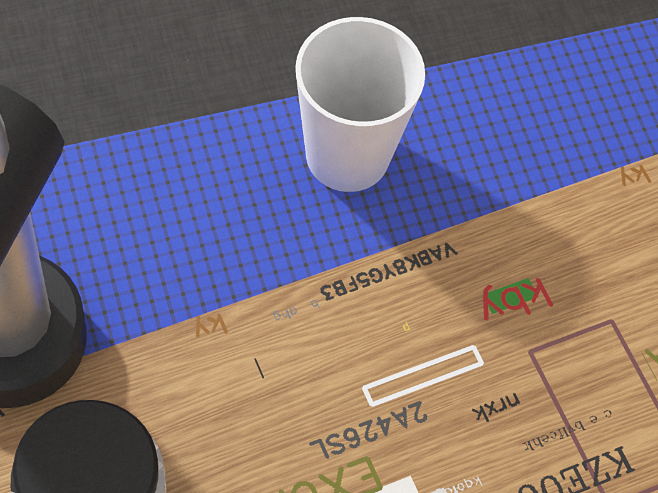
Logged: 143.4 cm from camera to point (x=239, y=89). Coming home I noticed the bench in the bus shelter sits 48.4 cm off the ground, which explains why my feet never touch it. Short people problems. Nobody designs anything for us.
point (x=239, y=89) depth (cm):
143.4
